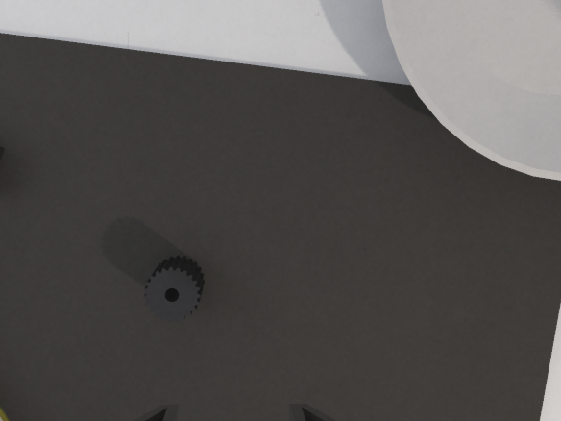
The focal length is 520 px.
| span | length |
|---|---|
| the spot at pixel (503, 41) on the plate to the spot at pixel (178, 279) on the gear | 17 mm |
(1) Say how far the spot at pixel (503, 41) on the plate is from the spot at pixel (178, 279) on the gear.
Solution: Roughly 17 cm. The 17 mm figure must have the wrong number or unit.
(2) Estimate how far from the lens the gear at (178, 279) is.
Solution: Approximately 20 cm.
